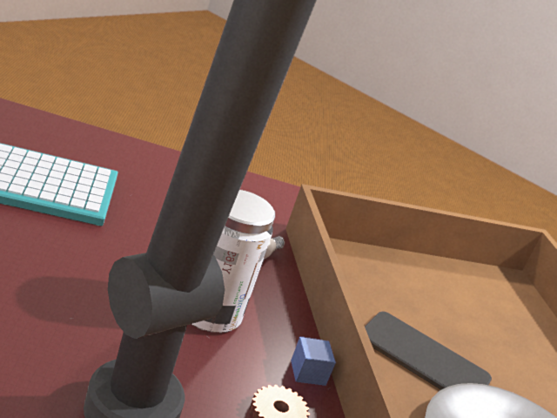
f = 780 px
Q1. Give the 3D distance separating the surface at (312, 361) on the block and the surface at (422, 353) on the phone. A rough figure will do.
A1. 7 in

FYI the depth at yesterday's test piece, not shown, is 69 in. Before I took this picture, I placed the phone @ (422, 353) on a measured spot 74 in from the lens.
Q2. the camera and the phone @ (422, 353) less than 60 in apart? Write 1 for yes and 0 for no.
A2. 0

